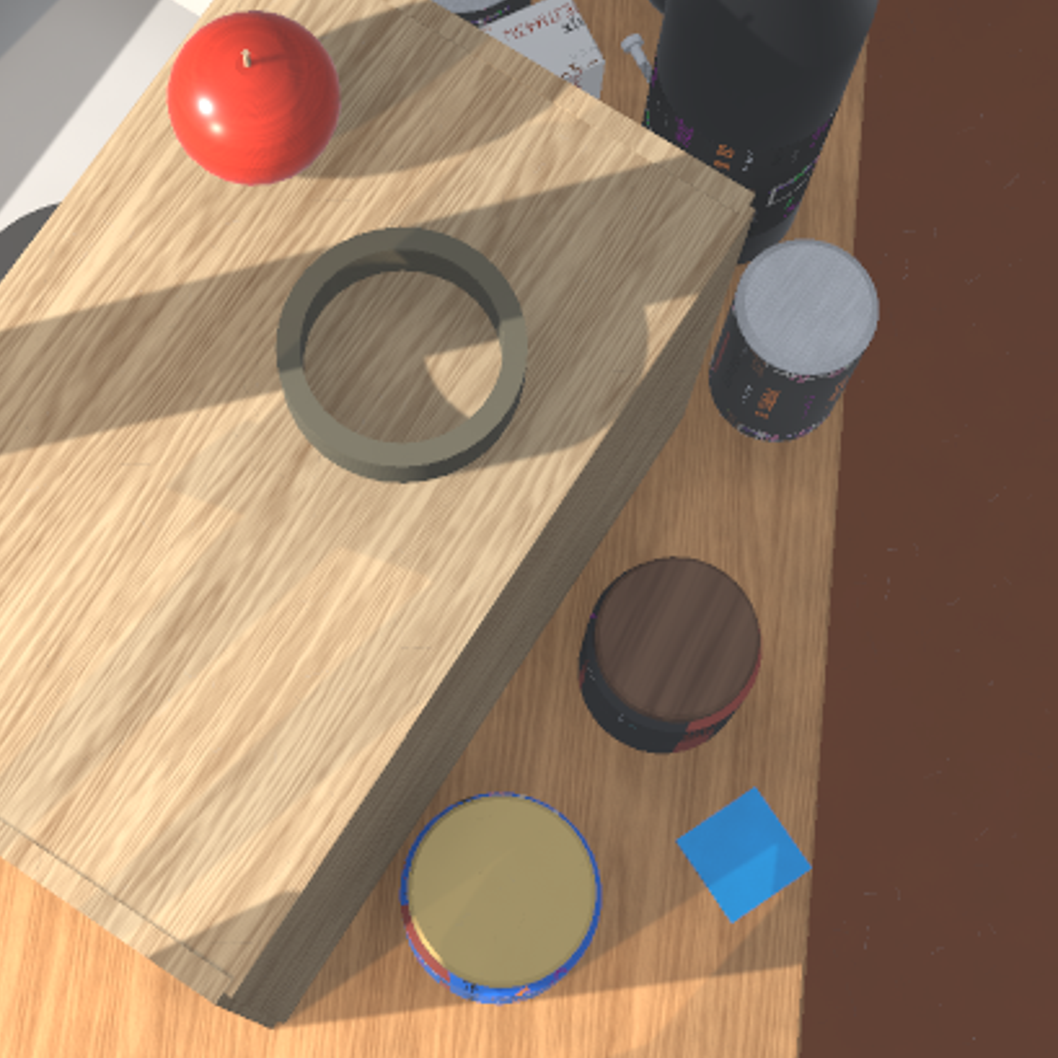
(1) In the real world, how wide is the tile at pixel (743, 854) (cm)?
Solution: Approx. 4.5 cm
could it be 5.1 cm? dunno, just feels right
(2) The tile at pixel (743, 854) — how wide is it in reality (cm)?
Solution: Approx. 4.5 cm
